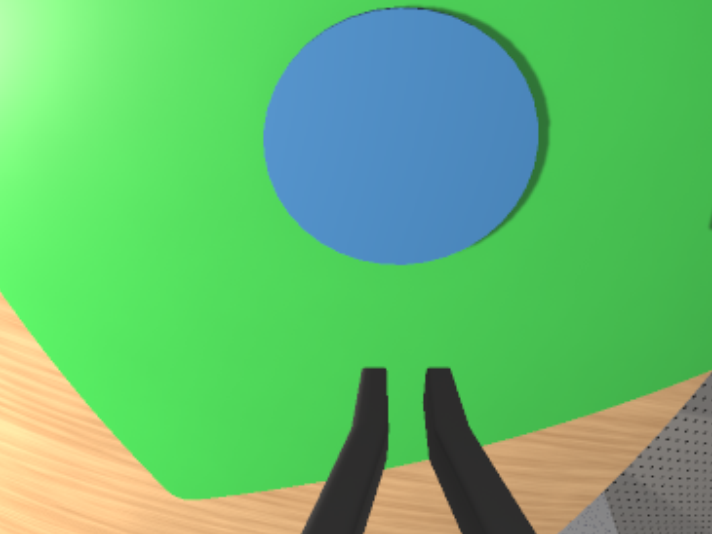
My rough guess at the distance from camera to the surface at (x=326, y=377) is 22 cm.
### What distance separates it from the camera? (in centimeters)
About 27 cm.

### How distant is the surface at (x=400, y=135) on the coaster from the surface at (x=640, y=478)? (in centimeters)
About 219 cm.

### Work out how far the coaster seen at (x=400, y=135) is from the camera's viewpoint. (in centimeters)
About 20 cm.

